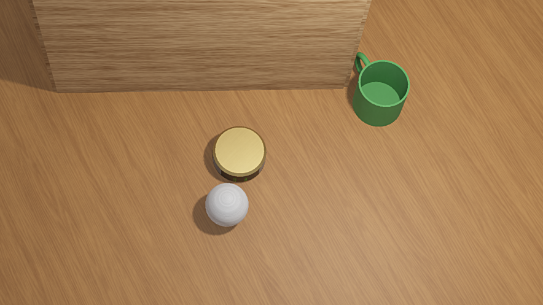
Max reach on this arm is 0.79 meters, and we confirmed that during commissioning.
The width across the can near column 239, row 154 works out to 0.08 meters.
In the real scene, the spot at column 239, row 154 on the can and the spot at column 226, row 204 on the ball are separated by 0.1 meters, point to point.
